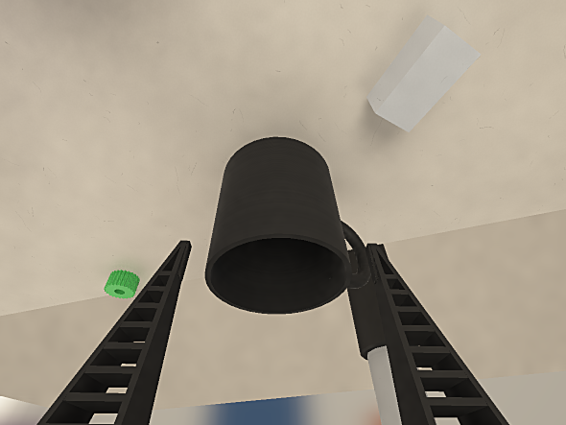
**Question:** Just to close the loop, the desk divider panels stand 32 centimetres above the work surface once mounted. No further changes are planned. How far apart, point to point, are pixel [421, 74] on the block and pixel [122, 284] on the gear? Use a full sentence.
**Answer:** The distance from pixel [421, 74] on the block to pixel [122, 284] on the gear is 32 centimetres.

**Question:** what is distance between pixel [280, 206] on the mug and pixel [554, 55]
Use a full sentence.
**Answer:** As the crow flies, pixel [280, 206] on the mug to pixel [554, 55] is 18 centimetres.

